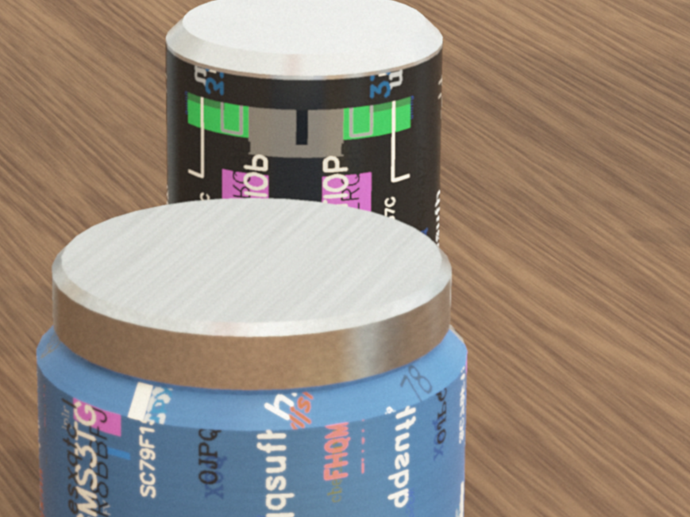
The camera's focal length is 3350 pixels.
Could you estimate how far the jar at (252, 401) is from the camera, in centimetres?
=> 64.5cm.
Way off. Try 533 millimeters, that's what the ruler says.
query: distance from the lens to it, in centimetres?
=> 53.3cm.
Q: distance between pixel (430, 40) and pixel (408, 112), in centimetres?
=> 1.6cm.
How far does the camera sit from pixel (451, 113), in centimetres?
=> 95.2cm.
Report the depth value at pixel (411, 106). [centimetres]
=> 64.8cm.
